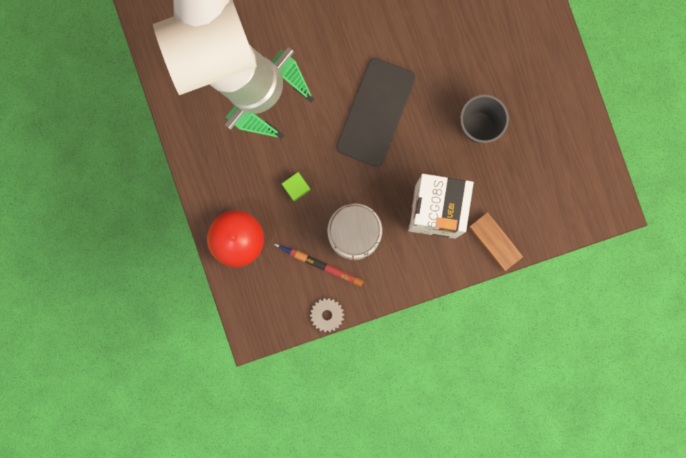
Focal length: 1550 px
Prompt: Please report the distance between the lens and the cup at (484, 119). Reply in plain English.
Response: I'd estimate 2.33 meters.

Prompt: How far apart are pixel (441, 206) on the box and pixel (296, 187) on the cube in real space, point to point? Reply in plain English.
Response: Just about 0.27 meters.

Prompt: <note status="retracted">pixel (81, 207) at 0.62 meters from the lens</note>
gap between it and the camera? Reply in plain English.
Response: Roughly 2.97 meters.

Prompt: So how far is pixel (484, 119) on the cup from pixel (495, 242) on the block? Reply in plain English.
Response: About 0.19 meters apart.

